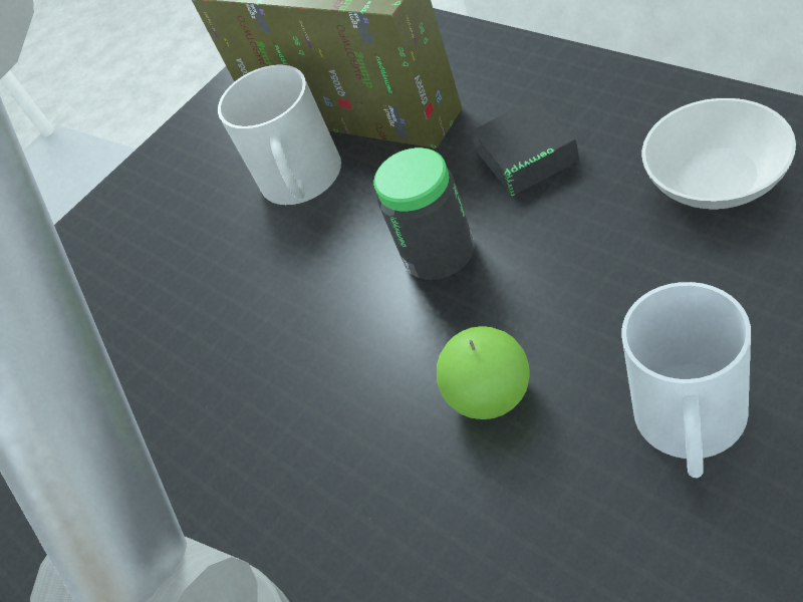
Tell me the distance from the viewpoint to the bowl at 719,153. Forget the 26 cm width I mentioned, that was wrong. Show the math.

Physical size ≈ 12.2 cm
Endpoints: (642, 154), (794, 154)
Apparent size = 794 − 642 = 152 px
Focal length ≈ 910 px
Distance = focal length × physical size / apparent size = 910 × 12.2 / 152 = 73.0 cm
